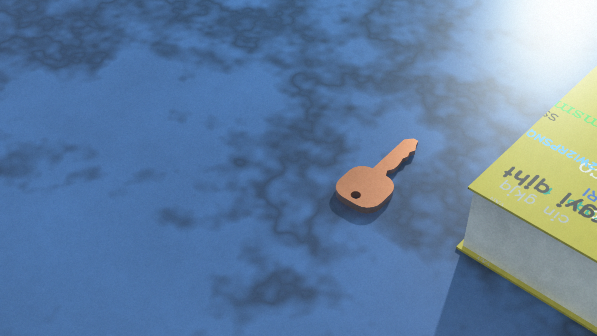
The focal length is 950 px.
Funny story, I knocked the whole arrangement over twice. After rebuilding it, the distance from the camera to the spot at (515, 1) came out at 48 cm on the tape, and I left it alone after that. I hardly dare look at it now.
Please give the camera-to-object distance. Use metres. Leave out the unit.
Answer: 0.48
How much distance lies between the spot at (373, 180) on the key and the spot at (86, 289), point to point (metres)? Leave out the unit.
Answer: 0.12
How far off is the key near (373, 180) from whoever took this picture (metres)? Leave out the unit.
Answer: 0.383
